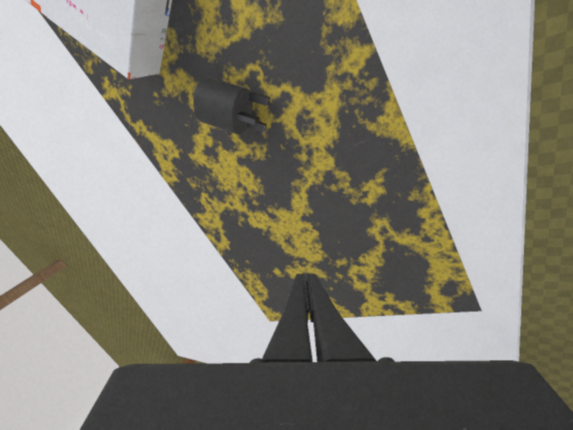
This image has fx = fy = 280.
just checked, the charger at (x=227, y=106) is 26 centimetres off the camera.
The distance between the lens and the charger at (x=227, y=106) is 26 centimetres.
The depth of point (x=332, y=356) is 10.1 centimetres.
